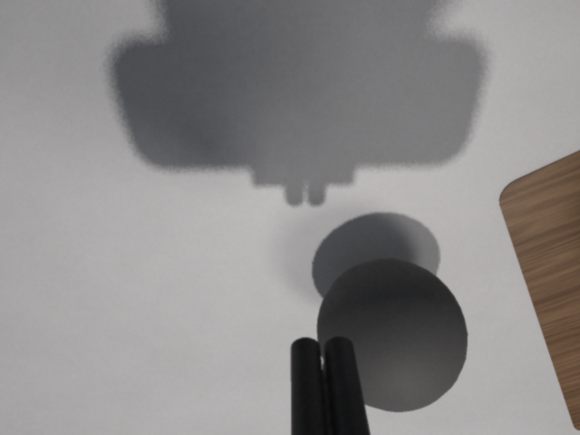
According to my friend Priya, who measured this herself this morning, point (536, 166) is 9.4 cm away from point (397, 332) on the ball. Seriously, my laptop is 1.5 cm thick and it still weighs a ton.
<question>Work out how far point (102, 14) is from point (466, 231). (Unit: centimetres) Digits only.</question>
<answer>17</answer>
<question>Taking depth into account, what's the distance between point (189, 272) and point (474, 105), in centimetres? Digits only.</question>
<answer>14.7</answer>
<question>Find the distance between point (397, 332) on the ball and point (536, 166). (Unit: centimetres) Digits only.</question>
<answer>9.4</answer>
